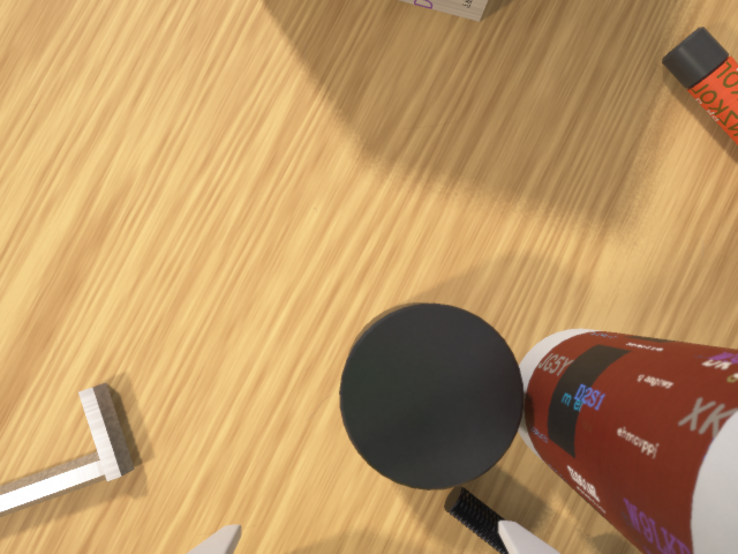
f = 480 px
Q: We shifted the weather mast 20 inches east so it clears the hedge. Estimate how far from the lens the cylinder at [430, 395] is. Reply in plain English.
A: I'd estimate 5 inches.
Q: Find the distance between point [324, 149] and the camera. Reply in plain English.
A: Around 7 inches.
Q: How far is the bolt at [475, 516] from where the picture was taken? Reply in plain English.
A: 6 inches from the camera.
